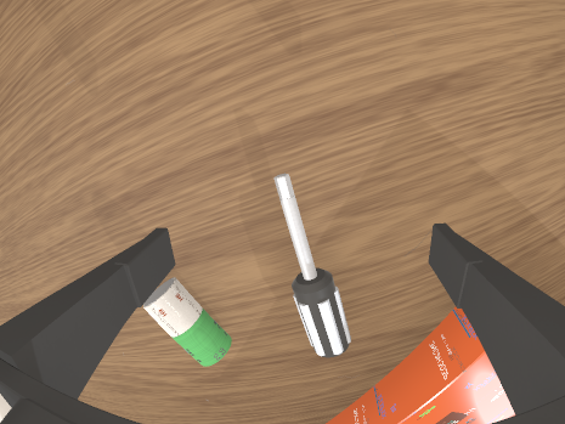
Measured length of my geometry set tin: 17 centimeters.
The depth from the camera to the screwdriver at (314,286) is 13.9 centimeters.
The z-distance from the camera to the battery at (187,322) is 15.2 centimeters.
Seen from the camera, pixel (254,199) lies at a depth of 14.7 centimeters.
